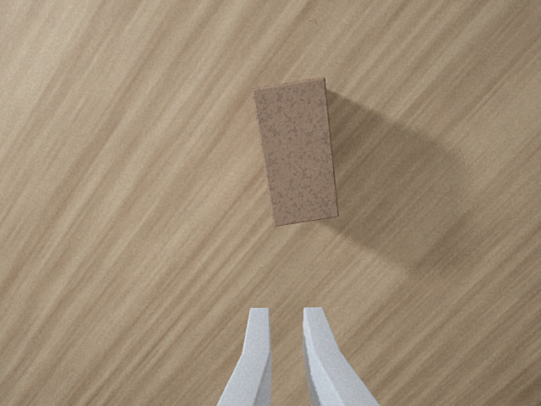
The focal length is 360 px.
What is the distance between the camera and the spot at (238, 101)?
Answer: 21.5 cm
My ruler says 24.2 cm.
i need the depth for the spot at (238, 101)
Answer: 24.2 cm
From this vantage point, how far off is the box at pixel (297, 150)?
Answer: 18.8 cm
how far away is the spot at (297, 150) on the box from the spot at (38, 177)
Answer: 18.9 cm
